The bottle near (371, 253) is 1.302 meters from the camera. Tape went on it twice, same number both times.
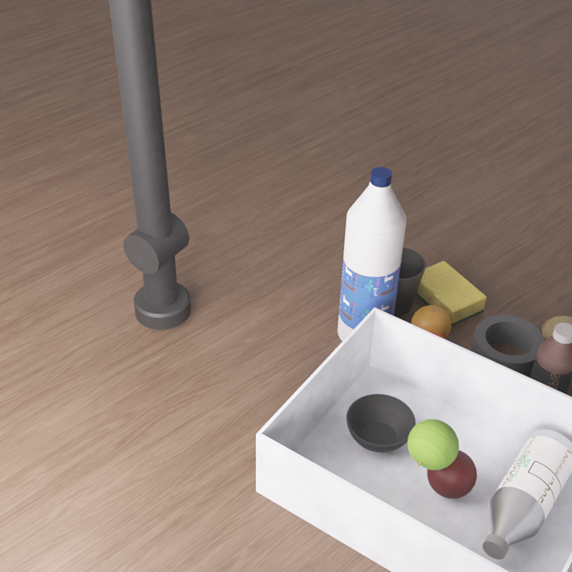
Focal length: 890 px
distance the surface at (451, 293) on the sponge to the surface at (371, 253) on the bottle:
0.247 meters
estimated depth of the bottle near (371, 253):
1.302 meters
